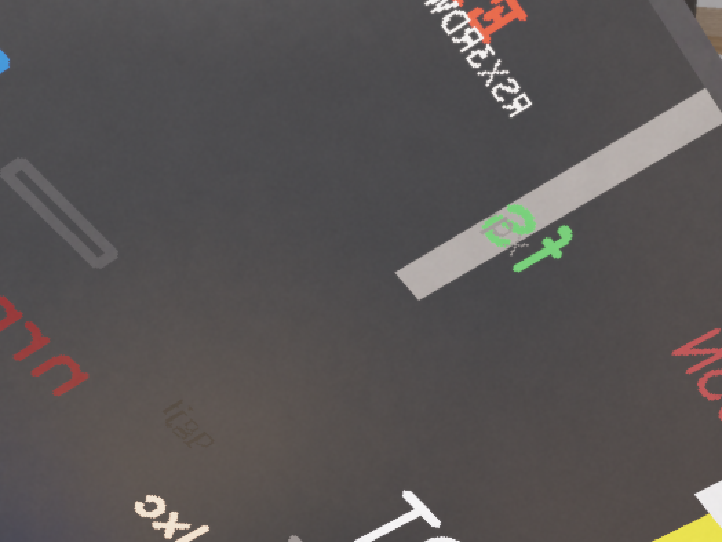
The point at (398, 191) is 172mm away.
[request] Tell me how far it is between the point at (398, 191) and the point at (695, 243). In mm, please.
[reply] 37mm
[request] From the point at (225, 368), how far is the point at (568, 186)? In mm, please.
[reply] 49mm
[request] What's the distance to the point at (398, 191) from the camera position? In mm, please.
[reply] 172mm
